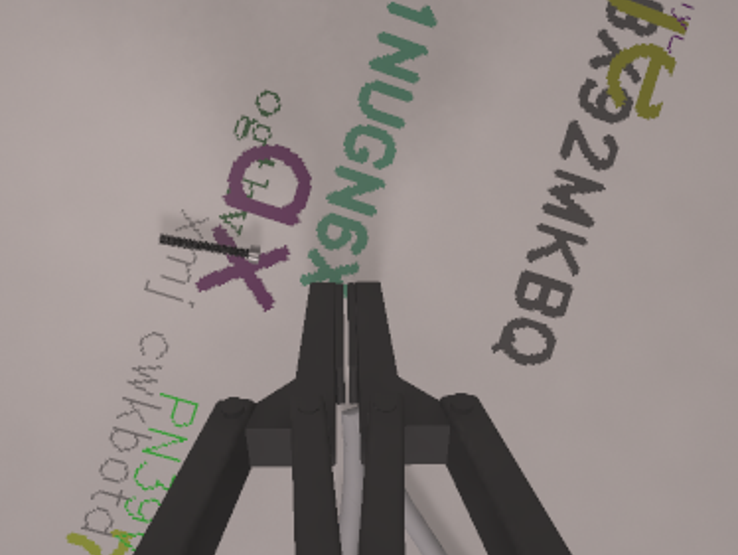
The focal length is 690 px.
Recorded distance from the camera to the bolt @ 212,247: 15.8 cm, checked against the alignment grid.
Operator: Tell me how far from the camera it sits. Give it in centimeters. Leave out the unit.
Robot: 15.8
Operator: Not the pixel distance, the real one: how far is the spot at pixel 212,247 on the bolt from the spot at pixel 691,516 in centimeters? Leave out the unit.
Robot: 14.1
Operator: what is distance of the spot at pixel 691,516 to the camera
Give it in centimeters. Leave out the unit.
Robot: 18.4
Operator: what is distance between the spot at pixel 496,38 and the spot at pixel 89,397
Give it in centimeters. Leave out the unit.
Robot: 13
